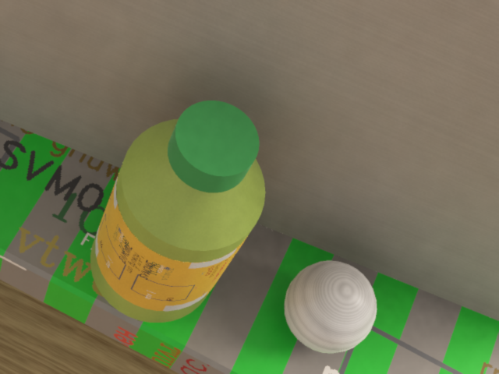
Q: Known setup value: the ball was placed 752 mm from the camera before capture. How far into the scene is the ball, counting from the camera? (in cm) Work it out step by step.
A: Depth ≈ 75.2 cm, as given
So the depth is 75.2 cm.
